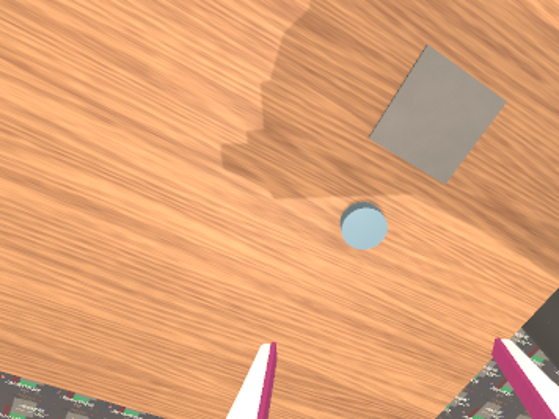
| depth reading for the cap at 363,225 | 198 mm. |
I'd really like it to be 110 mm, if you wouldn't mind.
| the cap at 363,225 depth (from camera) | 198 mm. |
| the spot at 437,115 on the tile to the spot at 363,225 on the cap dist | 83 mm. |
